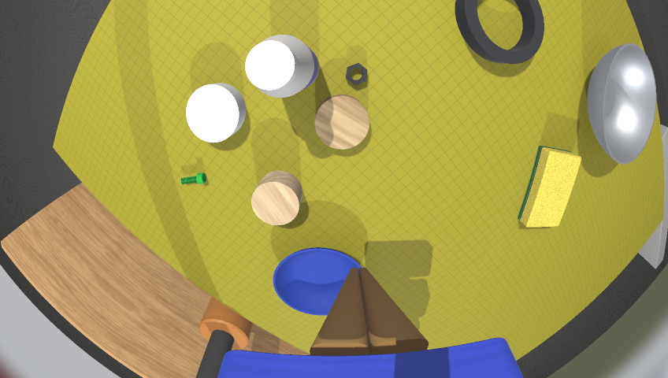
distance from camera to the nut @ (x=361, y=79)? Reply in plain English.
The depth is 249 mm.
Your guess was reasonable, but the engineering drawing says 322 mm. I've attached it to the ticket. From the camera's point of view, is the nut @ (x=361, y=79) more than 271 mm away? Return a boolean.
True
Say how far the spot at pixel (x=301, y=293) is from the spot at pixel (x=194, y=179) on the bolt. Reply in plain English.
Straight line: 265 mm.
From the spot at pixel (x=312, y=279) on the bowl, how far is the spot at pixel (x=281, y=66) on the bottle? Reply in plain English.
It comes to 367 mm.
